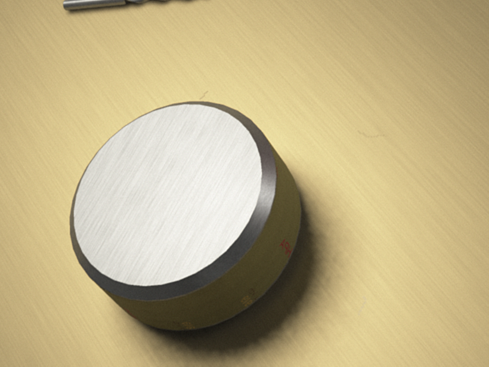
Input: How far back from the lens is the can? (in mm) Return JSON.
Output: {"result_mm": 539}
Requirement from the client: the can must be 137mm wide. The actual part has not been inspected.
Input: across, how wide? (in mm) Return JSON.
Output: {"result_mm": 83}
